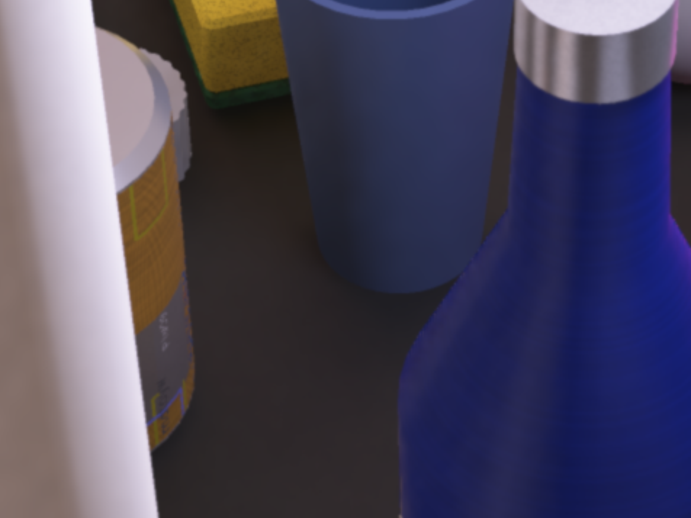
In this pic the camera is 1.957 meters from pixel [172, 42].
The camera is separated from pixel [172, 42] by 1.957 meters.
